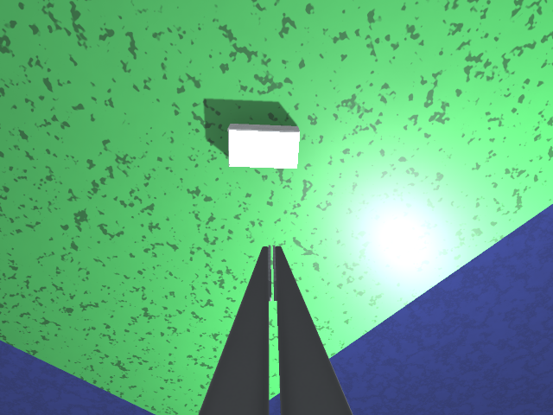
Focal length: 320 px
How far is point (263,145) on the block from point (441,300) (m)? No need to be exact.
1.75
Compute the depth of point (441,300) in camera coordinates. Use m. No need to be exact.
1.73
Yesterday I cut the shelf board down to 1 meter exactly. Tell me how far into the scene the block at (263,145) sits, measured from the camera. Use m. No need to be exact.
0.35
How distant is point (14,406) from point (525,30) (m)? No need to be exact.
2.97
